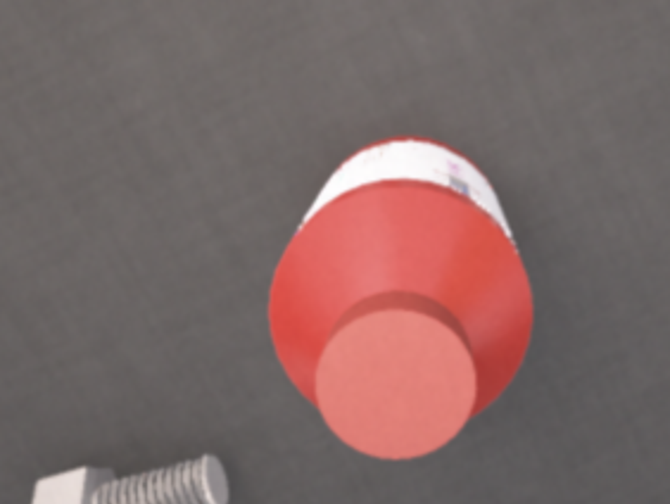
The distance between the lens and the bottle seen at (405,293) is 17 cm.
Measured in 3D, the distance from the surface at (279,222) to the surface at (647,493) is 17 cm.
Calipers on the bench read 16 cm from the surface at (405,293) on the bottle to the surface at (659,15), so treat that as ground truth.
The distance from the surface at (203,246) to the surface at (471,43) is 11 cm.
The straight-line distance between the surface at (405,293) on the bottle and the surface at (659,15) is 16 cm.
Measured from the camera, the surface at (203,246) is 31 cm away.
